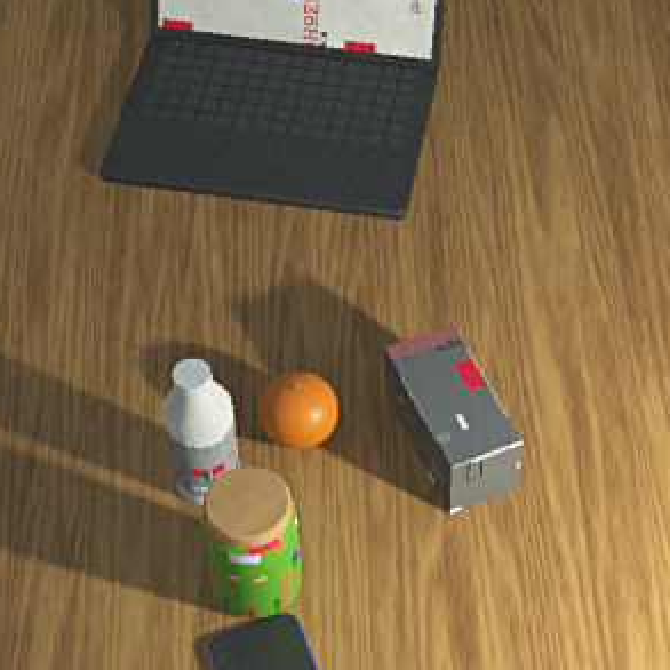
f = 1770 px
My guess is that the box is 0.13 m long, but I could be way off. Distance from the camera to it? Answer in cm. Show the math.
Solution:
Physical span ≈ 15.1 cm
Opposite edges: (410, 340), (494, 494)
Apparent span = √((494 − 410)² + (494 − 340)²) = 175 px
Distance = focal length × physical span ÷ apparent span = 1770 × 15.1 ÷ 175 = 152.7 cm
